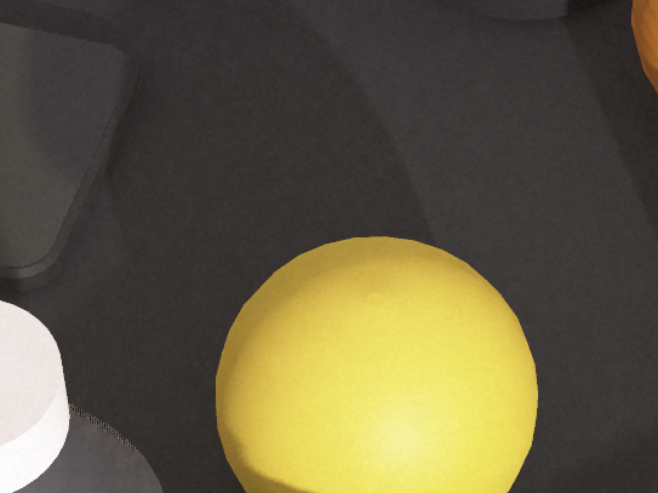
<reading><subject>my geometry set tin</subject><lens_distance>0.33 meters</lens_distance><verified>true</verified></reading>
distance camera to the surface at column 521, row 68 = 0.68 meters.
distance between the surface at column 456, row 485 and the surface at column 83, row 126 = 0.154 meters.
